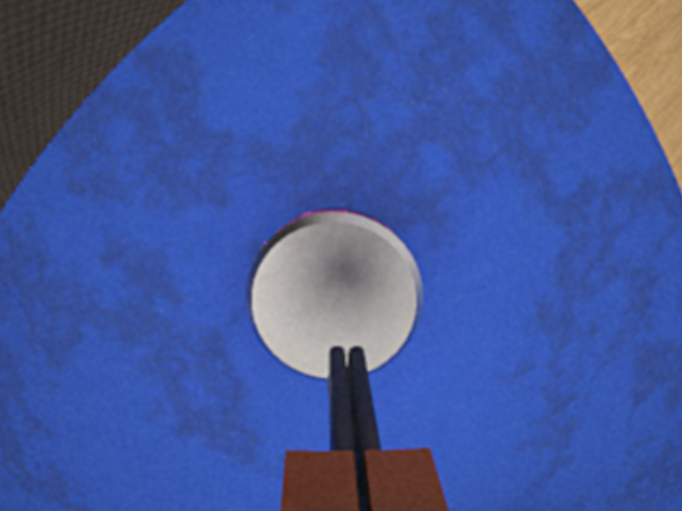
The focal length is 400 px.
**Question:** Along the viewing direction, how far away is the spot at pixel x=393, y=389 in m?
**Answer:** 0.233 meters.

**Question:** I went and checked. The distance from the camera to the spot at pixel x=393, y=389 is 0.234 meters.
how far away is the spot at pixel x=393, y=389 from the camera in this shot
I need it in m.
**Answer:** 0.234 meters.

